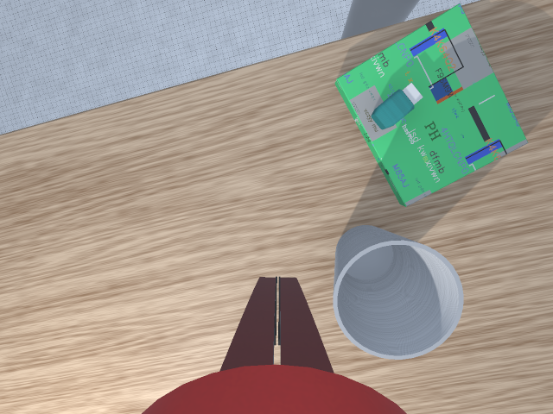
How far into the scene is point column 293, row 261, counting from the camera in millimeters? 326 mm
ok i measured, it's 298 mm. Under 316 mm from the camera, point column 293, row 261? Yes
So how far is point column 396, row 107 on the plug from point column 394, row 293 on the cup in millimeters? 151 mm
